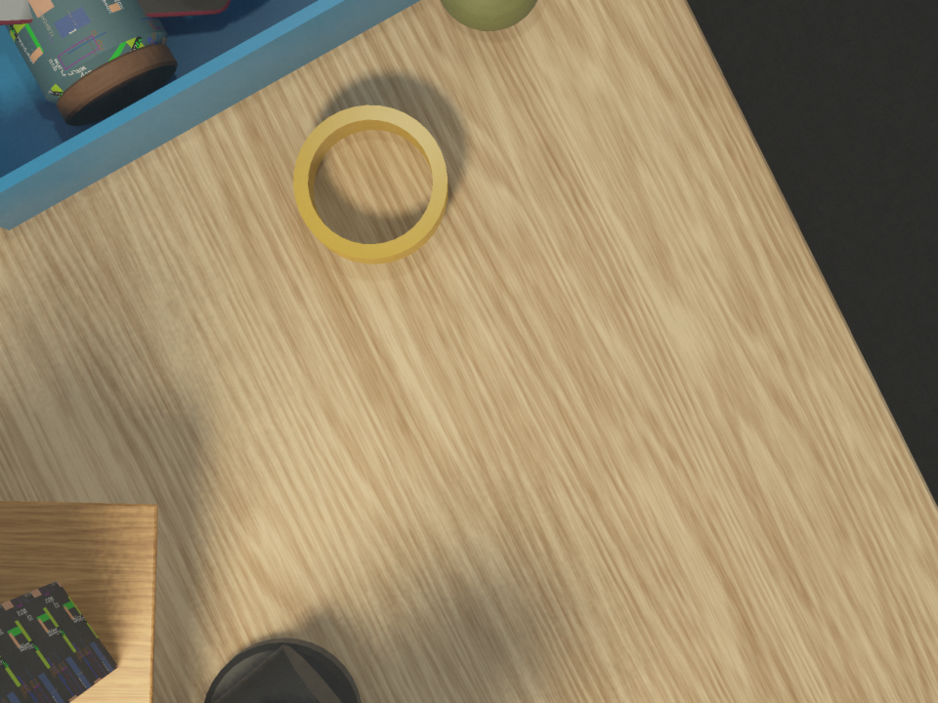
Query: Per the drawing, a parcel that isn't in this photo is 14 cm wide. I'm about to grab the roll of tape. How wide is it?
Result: 10 cm
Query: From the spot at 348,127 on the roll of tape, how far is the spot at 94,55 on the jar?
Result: 16 cm
